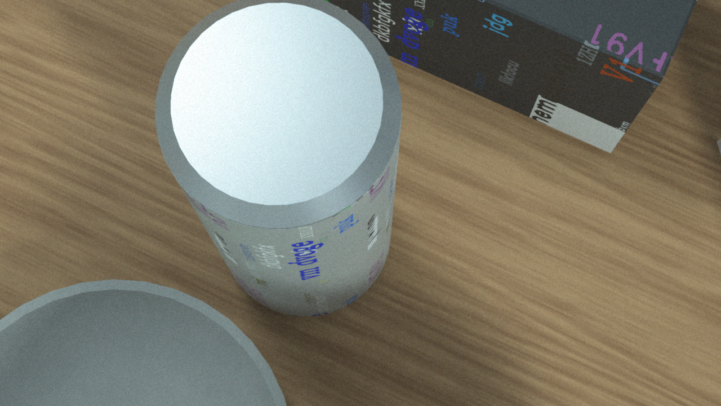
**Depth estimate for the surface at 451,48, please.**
about 37 cm

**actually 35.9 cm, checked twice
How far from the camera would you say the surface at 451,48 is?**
35.9 cm

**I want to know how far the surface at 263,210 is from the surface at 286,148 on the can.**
about 1.4 cm

